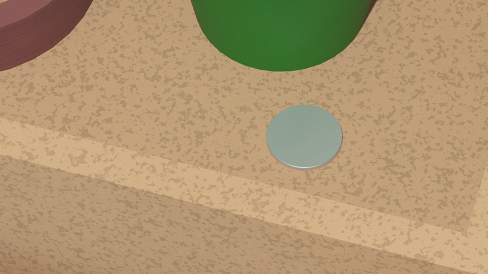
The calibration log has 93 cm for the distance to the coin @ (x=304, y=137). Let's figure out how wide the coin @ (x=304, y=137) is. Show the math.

Distance ≈ 93.0 cm (given)
Endpoints: (266, 137), (342, 137)
Apparent size = 342 - 266 = 76 px
Focal length ≈ 2440 px
Physical size = distance * apparent size / focal length = 93.0 * 76 / 2440 = 2.9 cm
